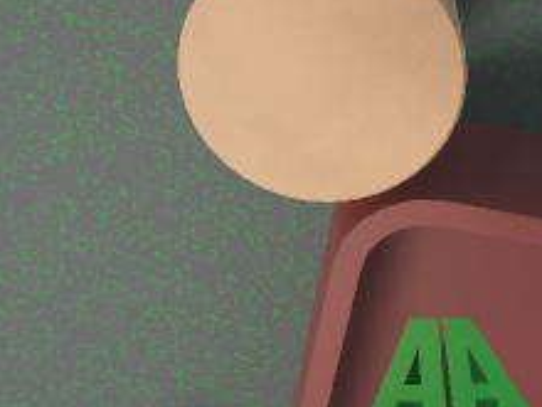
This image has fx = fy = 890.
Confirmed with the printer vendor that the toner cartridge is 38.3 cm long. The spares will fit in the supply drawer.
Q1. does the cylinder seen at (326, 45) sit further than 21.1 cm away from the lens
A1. no

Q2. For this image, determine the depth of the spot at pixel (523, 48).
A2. approx. 20 cm

